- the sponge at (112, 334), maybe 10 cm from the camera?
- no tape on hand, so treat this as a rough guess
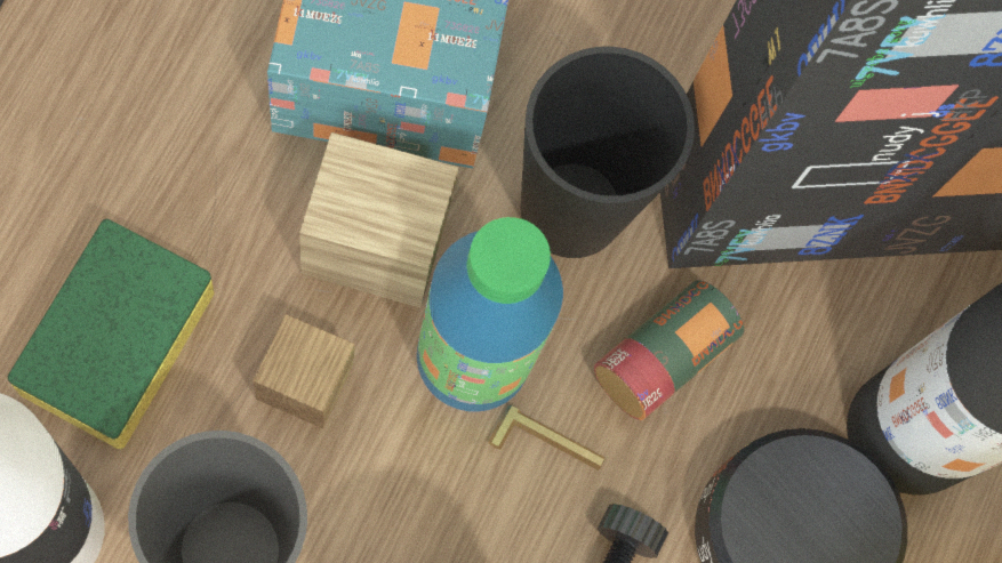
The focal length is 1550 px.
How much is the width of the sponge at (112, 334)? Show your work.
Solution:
Distance from the camera ≈ 69.3 cm
Edges: (55, 298), (170, 366)
Apparent span = sqrt((170 - 55)^2 + (366 - 298)^2) = 134 px
Physical span = distance from the camera * apparent span / focal length = 69.3 * 134 / 1550 = 6.0 cm
